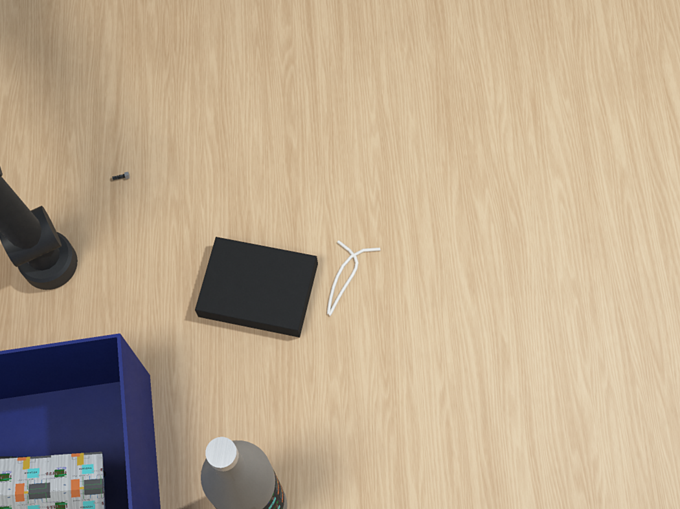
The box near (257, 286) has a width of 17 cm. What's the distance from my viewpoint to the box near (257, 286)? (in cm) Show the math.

True size = 17.0 cm (as stated)
Edge pixels: (205, 275), (309, 297)
Size in the image = √((309 − 205)² + (297 − 275)²) = 106 px
Focal length ≈ 1110 px
Depth = focal length × true size / size in the image = 1110 × 17.0 / 106 = 178.0 cm
